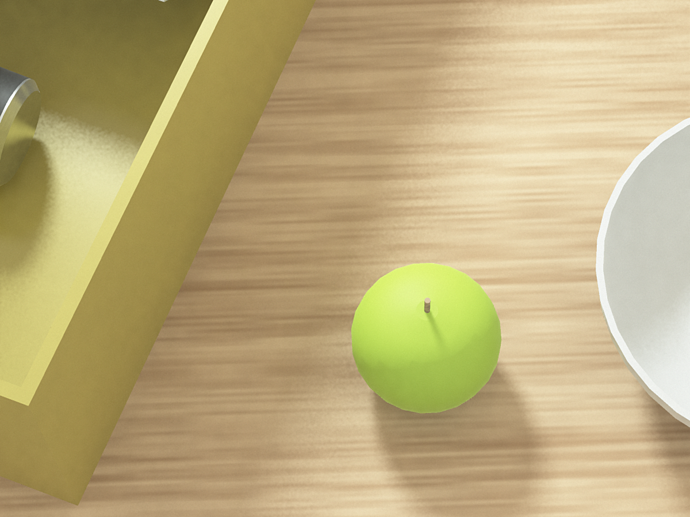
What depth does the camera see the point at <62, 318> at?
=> approx. 71.1 cm
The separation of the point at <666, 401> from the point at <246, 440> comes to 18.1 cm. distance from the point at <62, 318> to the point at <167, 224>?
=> approx. 9.6 cm
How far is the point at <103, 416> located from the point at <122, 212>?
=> approx. 10.9 cm
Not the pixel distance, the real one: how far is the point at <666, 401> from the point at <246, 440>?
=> 18.1 cm
